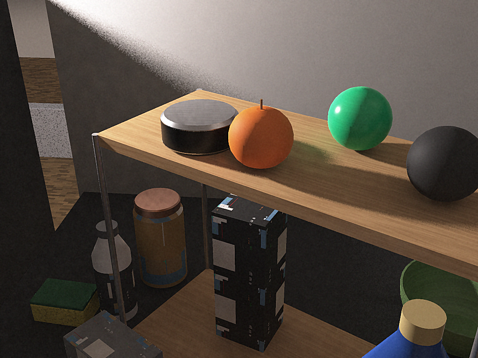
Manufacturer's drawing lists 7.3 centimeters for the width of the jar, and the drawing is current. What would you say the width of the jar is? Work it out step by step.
True size = 7.3 cm, as given
Answer: 7.3 cm
